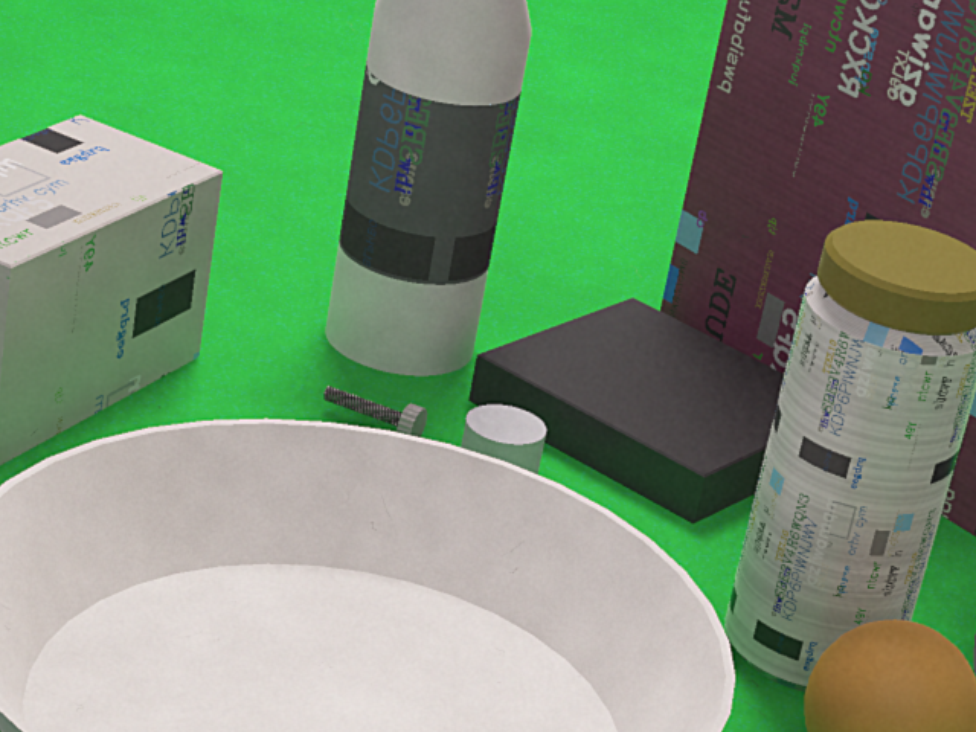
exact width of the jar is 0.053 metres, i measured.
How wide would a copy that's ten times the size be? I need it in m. 0.53 metres
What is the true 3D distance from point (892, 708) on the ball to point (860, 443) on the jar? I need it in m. 0.077 metres
